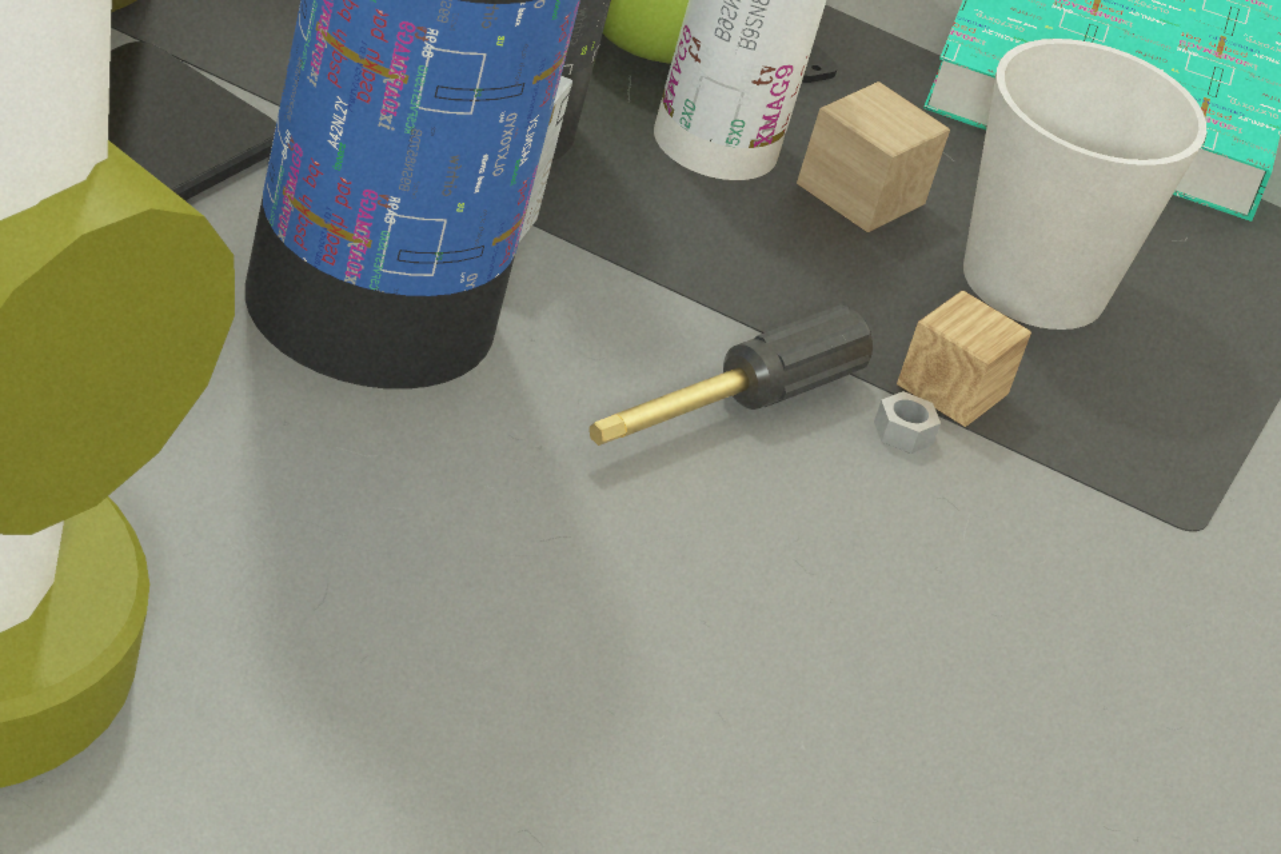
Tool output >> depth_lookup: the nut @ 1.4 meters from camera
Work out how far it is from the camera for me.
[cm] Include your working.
Depth = 140.0 cm (from the question)
Answer: 140.0 cm
